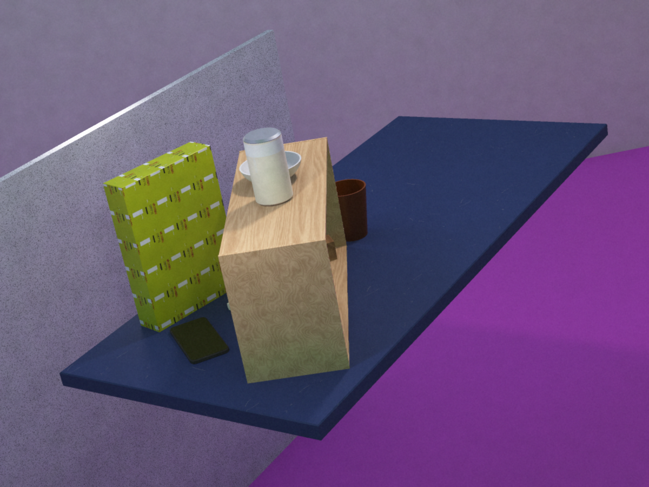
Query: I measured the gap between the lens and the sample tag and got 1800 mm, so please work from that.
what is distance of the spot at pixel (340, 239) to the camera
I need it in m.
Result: Close to 2.42 metres.
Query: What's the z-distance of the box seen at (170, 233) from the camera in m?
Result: Looks like 2.21 metres.
